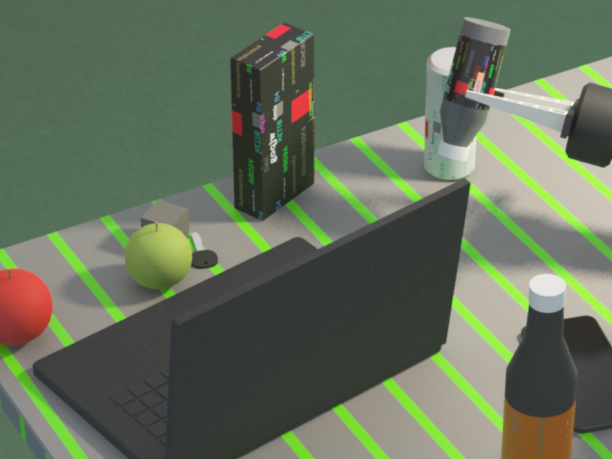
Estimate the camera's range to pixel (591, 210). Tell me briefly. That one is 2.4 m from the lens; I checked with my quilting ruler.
From what you told me, 2.4 m.
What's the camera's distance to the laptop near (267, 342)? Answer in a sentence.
The depth is 2 m.
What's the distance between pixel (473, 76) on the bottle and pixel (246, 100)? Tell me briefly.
Straight line: 0.2 m.
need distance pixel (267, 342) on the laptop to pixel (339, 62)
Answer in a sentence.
I get 2.4 m.
